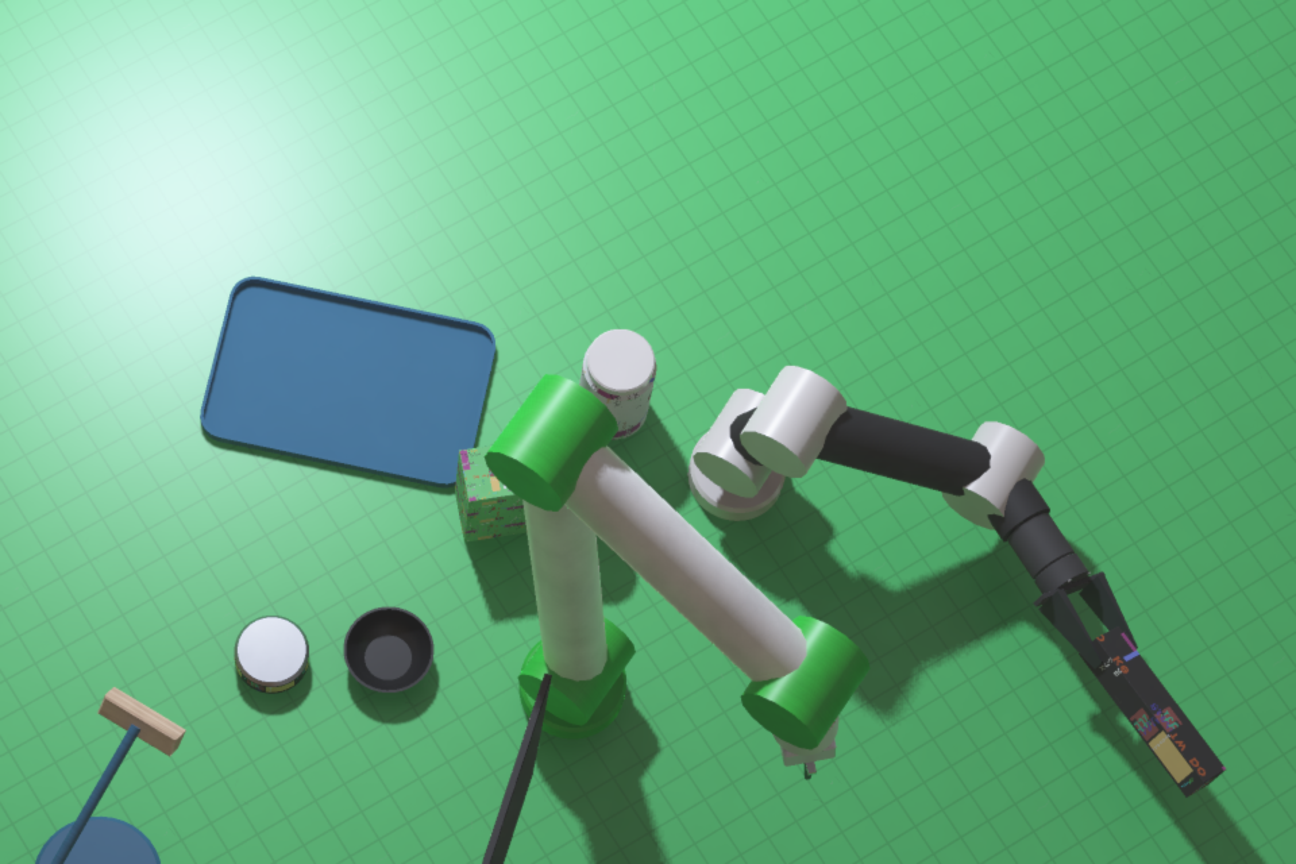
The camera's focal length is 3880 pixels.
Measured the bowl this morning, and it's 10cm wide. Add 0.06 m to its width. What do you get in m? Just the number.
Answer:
0.16
